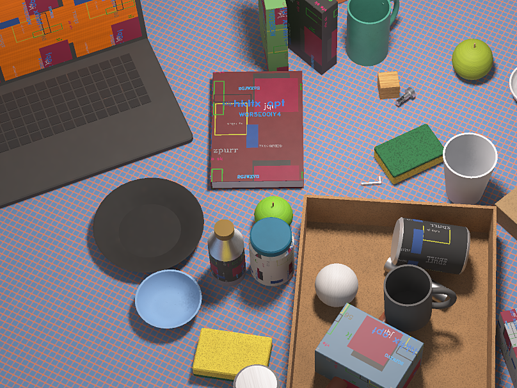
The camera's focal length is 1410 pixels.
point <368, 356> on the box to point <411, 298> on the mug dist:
0.14m.
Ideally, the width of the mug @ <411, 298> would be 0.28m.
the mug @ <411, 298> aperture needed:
0.09m.
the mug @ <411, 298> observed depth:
2.15m.
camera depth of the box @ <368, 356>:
2.05m.
